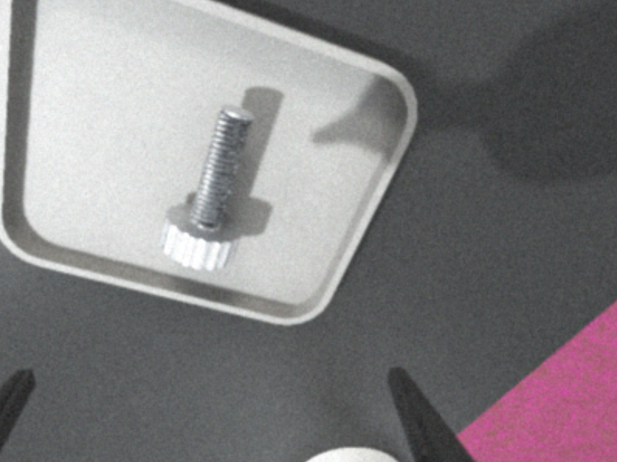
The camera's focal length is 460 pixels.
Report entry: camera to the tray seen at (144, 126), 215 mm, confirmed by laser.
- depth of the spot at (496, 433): 1391 mm.
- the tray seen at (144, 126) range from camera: 215 mm.
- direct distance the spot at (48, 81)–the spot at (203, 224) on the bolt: 94 mm.
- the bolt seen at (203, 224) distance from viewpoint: 214 mm.
